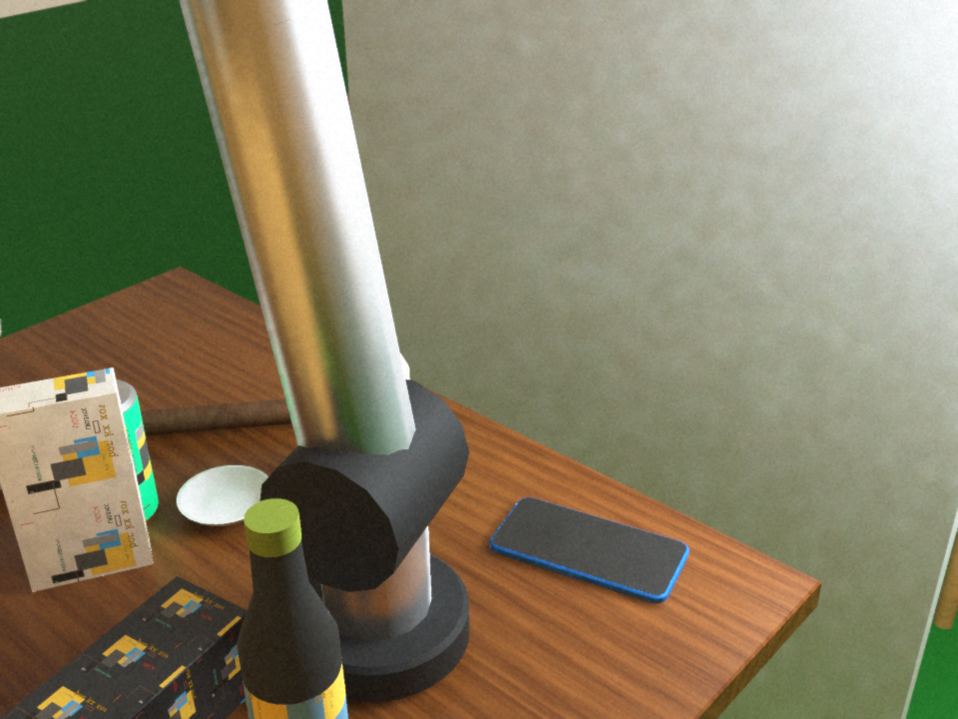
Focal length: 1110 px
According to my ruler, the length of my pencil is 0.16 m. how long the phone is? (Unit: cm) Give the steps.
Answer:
Depth ≈ 91.9 cm
Opposite edges: (503, 520), (677, 576)
Size in the image = √((677 − 503)² + (576 − 520)²) = 183 px
Real size = depth × size in the image ÷ focal length = 91.9 × 183 ÷ 1110 = 15.2 cm
